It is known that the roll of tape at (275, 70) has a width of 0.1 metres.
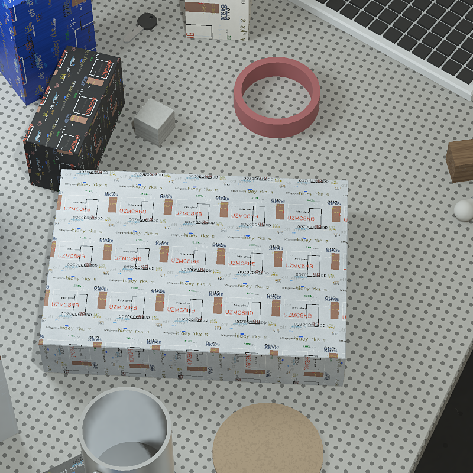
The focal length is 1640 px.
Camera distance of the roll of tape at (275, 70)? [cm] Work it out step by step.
Actual span = 10.0 cm, as given
Edge pixels: (234, 97), (319, 97)
Span in the image = 319 - 234 = 85 px
Depth = focal length · actual span / span in the image = 1640 · 10.0 / 85 = 192.9 cm
